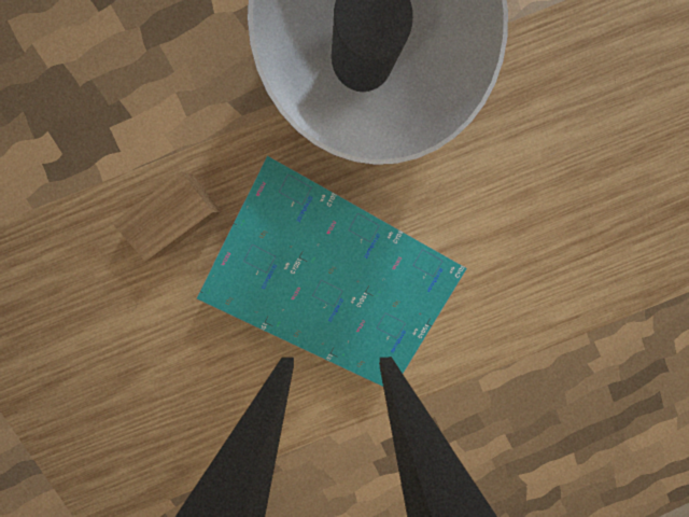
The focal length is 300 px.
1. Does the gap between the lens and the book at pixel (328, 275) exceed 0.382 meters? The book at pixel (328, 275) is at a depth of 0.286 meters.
no
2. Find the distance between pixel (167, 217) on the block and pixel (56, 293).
0.15 meters
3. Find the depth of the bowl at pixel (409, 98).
0.287 meters
